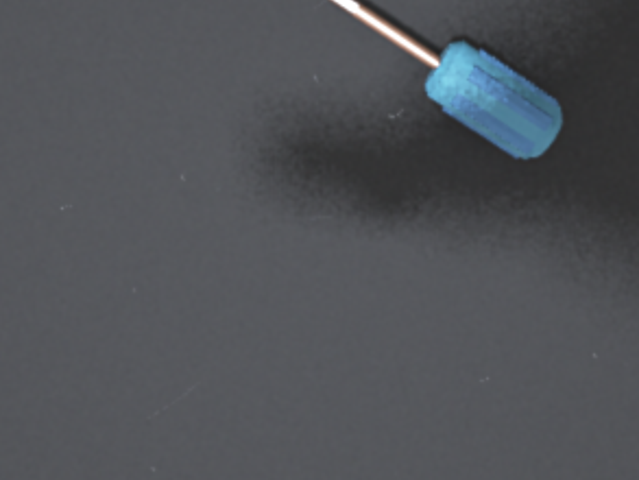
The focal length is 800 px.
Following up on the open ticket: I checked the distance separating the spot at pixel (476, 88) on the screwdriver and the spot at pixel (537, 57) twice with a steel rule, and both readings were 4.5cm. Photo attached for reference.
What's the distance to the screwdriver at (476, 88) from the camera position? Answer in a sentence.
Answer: The camera is 35cm from the screwdriver at (476, 88).
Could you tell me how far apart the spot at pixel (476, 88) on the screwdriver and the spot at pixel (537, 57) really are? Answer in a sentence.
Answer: I get 4.5cm.
